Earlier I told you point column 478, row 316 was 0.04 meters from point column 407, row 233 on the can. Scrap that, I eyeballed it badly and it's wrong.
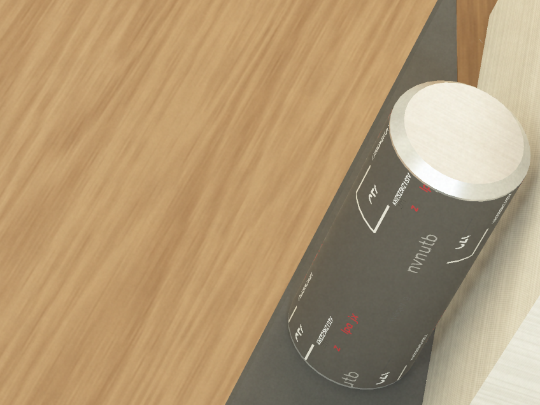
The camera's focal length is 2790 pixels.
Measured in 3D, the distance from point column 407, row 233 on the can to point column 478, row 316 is 0.05 meters.
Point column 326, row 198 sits 2.23 meters from the camera.
